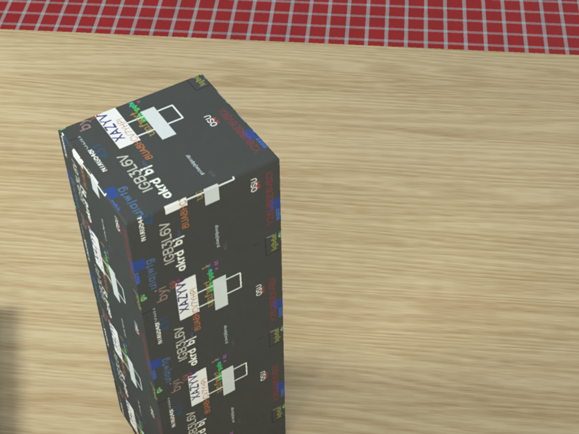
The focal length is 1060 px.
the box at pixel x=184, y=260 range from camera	18.2 inches
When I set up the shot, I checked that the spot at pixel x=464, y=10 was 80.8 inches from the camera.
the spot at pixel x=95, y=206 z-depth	18.3 inches
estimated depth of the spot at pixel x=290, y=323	26.6 inches
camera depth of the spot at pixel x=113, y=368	23.3 inches
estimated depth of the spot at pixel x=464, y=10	80.8 inches
